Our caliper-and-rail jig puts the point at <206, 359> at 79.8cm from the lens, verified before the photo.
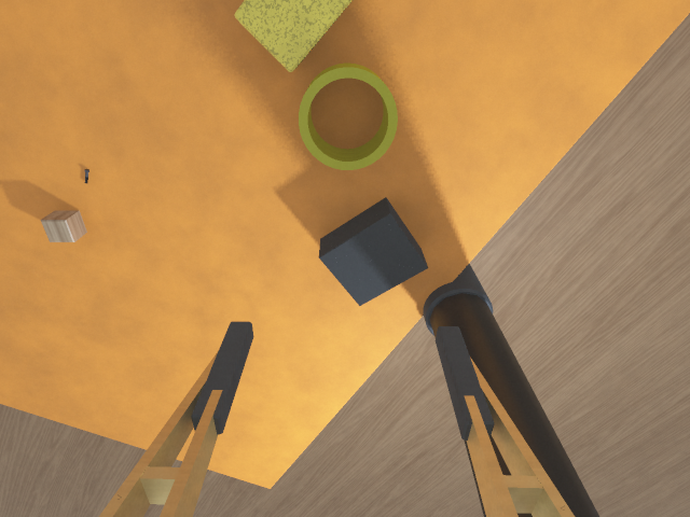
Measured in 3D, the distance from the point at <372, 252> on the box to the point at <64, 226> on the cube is 47.1cm.
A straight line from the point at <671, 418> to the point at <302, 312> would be 250.4cm long.
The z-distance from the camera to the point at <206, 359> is 79.8cm.
